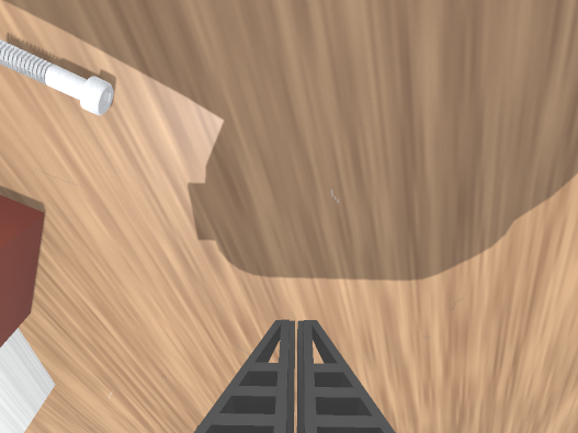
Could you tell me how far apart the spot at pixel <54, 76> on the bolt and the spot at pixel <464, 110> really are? approximately 11 centimetres
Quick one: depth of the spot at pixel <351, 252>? approximately 12.4 centimetres
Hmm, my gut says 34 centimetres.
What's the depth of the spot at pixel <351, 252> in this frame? approximately 12.4 centimetres
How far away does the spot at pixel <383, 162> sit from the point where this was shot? approximately 10.5 centimetres
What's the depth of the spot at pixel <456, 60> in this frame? approximately 8.9 centimetres
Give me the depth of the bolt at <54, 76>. approximately 8.9 centimetres
